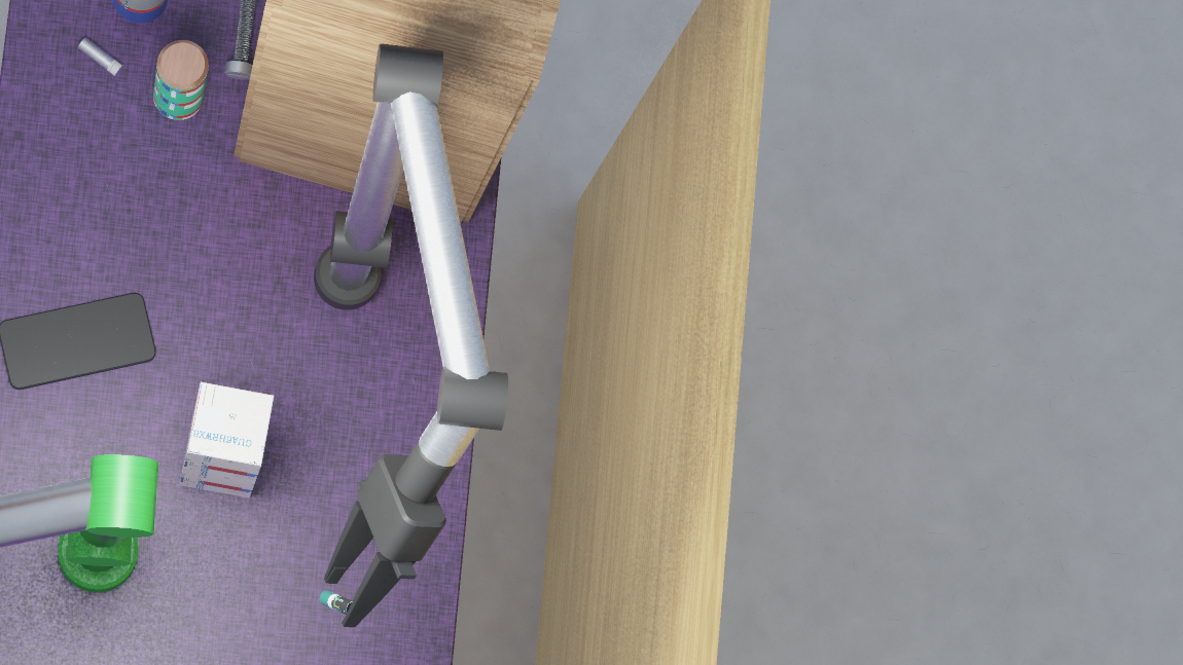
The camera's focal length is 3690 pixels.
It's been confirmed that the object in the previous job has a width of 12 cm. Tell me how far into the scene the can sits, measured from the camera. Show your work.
Actual size ≈ 5.2 cm
Edges: (155, 75), (205, 84)
Size in the image = √((205 - 155)² + (84 - 75)²) = 51 px
Depth = focal length · actual size / size in the image = 3690 · 5.2 / 51 = 376.2 cm
